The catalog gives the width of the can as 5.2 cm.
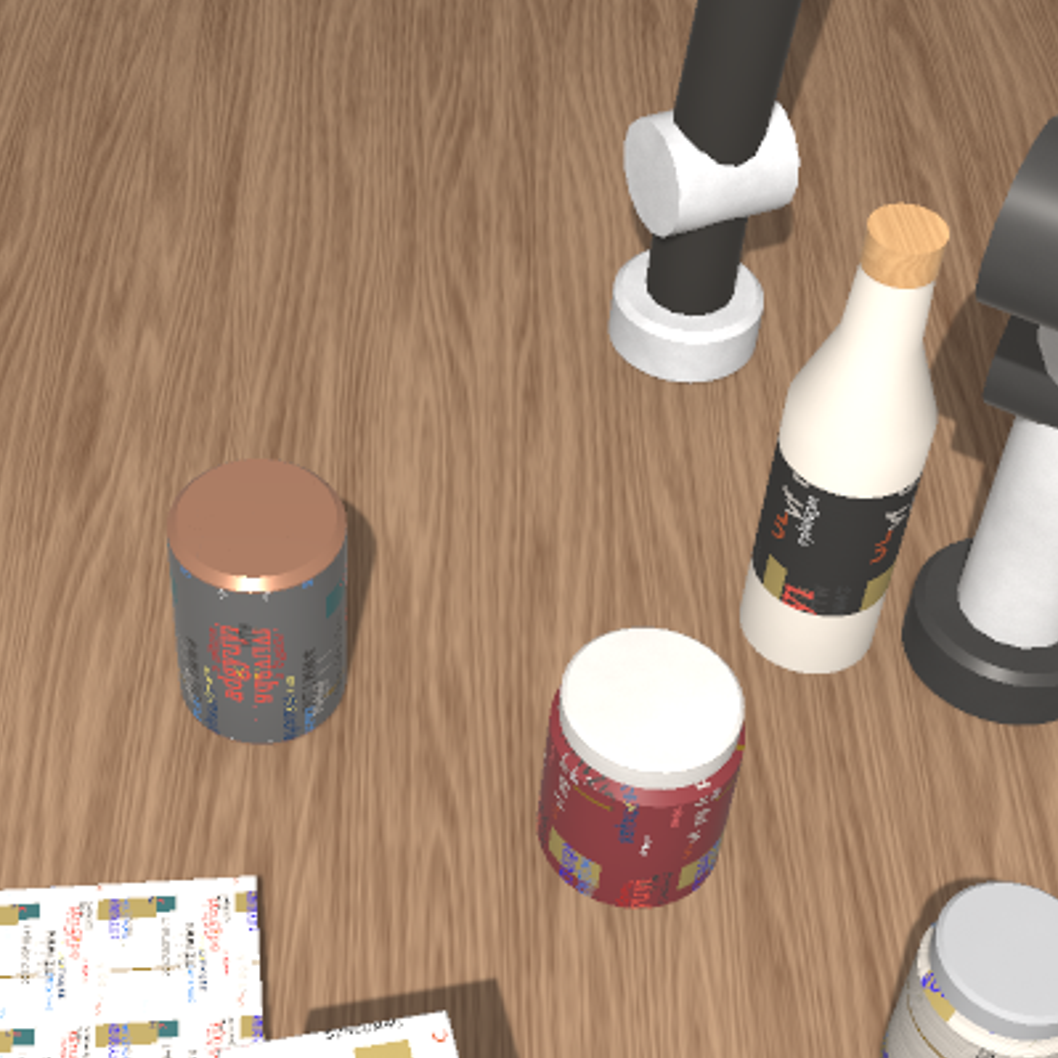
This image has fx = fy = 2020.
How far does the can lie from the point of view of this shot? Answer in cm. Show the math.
Actual span = 5.2 cm, as given
Opposite edges: (173, 601), (346, 601)
Span in the image = 346 - 173 = 173 px
Depth = focal length * actual span / span in the image = 2020 * 5.2 / 173 = 60.7 cm
